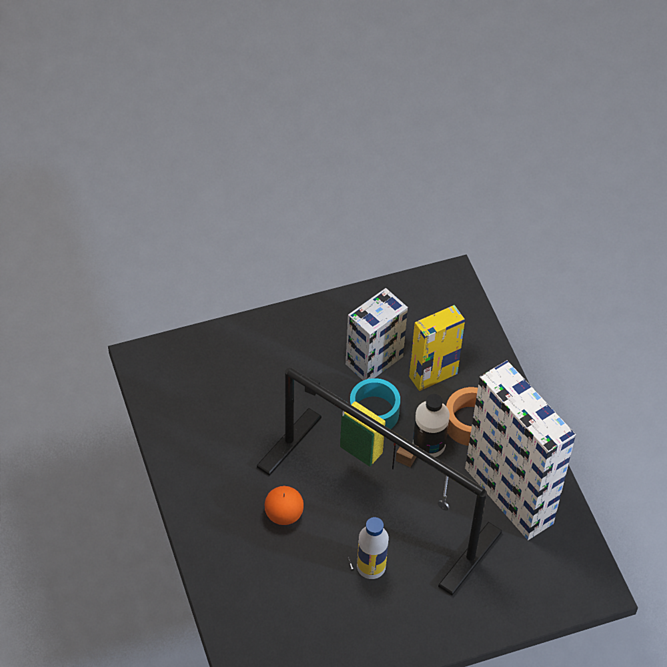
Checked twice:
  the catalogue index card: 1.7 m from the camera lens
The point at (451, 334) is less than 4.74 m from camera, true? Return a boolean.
true
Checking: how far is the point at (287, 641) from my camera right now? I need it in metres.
3.04
